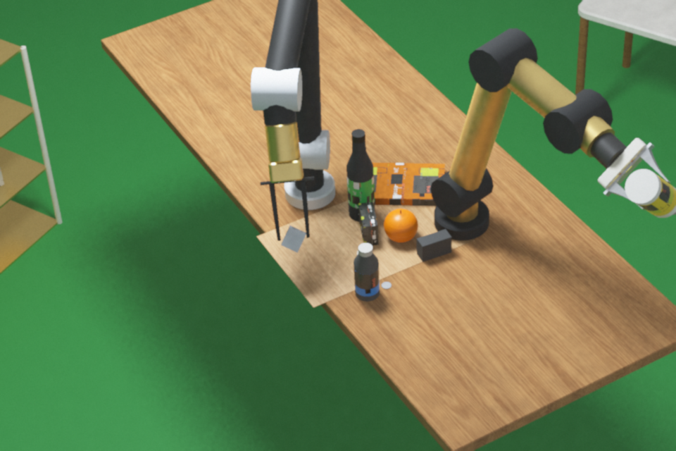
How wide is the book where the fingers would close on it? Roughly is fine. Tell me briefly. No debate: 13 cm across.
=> 13 cm wide.
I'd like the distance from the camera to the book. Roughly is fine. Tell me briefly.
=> Depth: 369 cm.
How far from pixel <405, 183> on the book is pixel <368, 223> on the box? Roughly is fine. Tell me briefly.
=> It comes to 20 cm.
